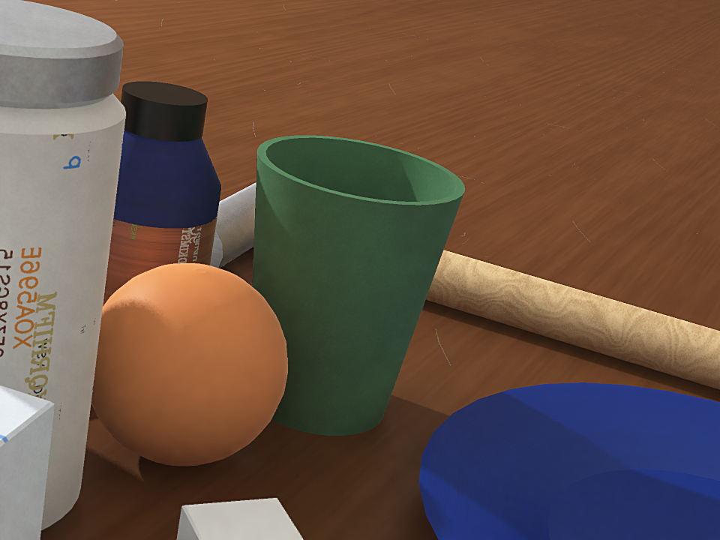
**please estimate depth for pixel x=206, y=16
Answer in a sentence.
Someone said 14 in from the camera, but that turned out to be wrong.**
Seen from the camera, pixel x=206, y=16 lies at a depth of 45 in.

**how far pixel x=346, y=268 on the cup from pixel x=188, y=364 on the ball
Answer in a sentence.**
As the crow flies, pixel x=346, y=268 on the cup to pixel x=188, y=364 on the ball is 3 in.

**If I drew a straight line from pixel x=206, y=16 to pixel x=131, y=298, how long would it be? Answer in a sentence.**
Measured point to point, pixel x=206, y=16 and pixel x=131, y=298 are 32 in apart.

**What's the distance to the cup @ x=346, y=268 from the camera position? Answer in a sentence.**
The distance between the lens and the cup @ x=346, y=268 is 16 in.

